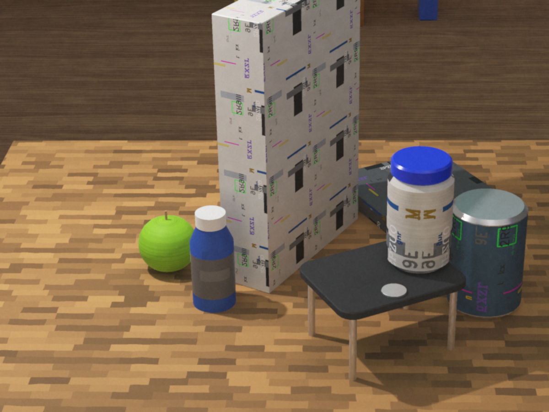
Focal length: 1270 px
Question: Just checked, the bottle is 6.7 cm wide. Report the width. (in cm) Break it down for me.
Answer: True size: about 6.7 cm (as stated)
So the width is 6.7 cm.
